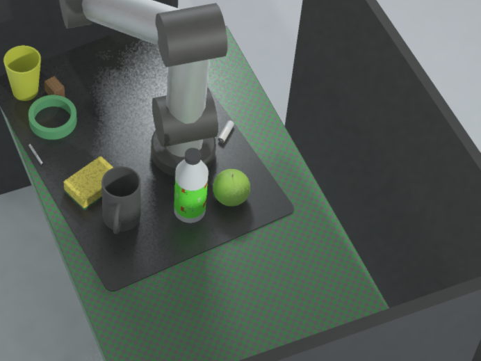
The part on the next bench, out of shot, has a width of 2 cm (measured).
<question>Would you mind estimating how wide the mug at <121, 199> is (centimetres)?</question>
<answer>7</answer>
